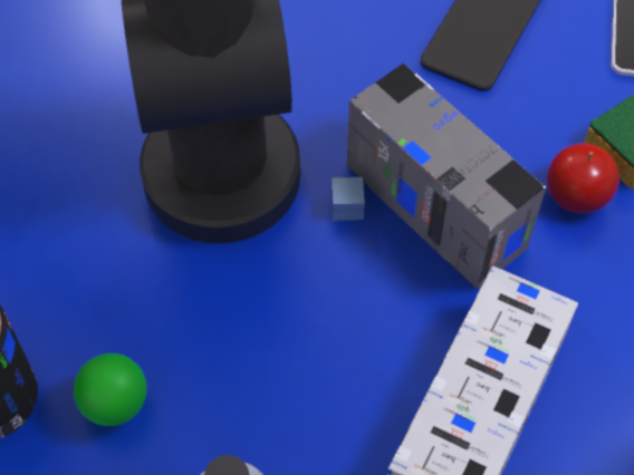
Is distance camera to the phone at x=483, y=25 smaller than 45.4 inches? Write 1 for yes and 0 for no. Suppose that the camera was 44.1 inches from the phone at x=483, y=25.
1
